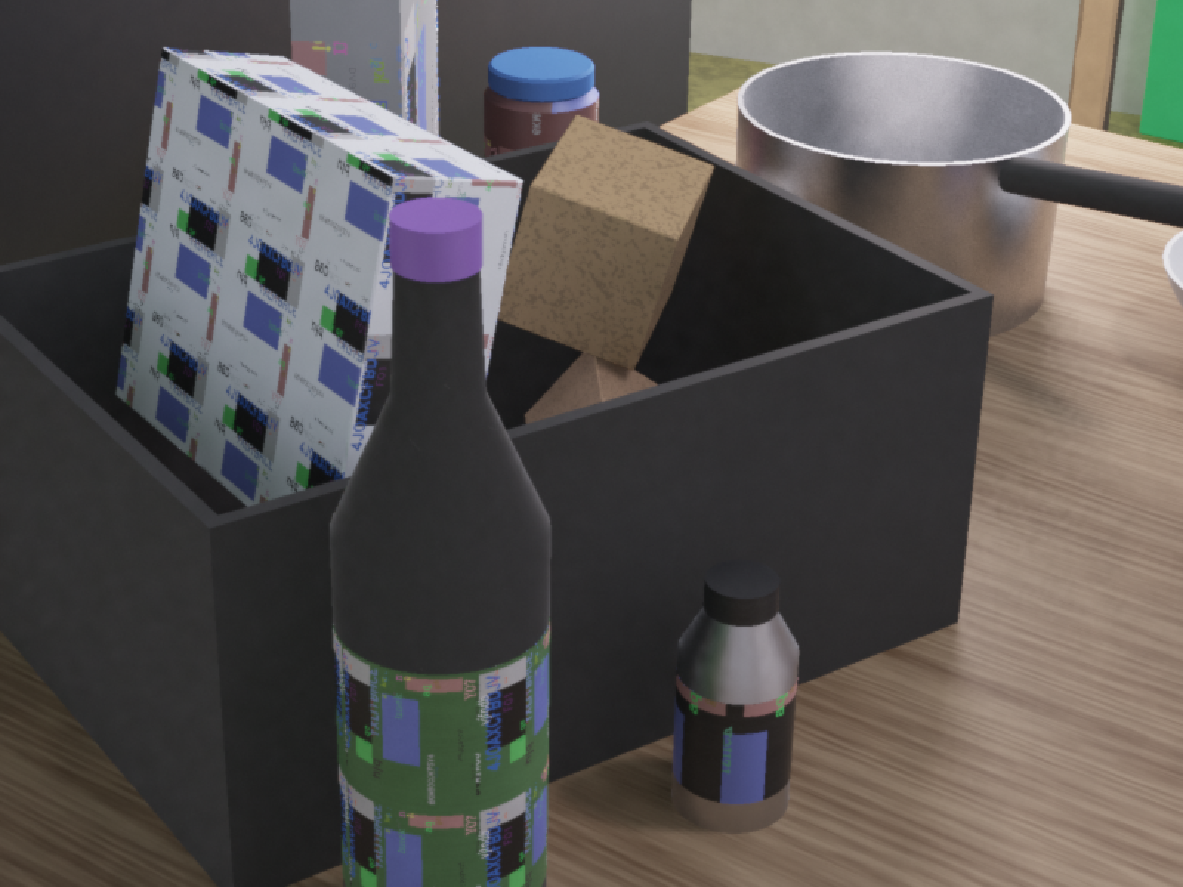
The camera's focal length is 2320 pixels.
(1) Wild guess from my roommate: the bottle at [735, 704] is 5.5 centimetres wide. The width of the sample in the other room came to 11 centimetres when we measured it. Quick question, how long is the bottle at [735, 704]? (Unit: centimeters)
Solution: 11.4
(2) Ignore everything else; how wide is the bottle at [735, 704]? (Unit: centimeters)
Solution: 4.8
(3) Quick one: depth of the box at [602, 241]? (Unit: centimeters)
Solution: 104
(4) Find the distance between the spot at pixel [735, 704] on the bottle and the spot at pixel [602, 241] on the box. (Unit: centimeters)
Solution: 23.4
